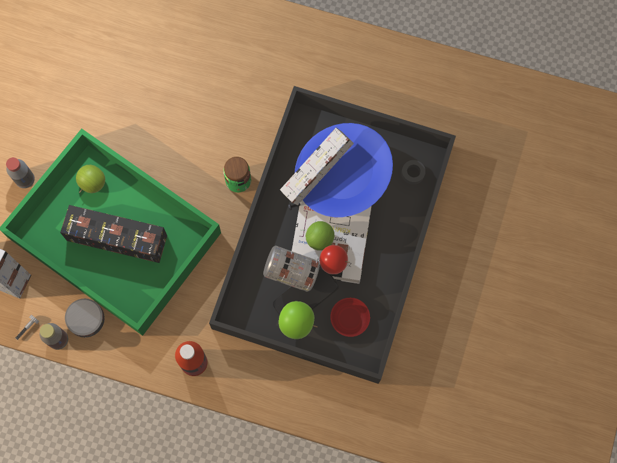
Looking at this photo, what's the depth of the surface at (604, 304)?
7.9 ft.
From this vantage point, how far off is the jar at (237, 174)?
7.8 ft.
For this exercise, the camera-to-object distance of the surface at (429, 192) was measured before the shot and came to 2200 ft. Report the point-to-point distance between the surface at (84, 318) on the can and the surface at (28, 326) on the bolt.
0.4 ft.
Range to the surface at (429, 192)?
Roughly 8.1 ft. The 2200 ft figure must have the wrong number or unit.
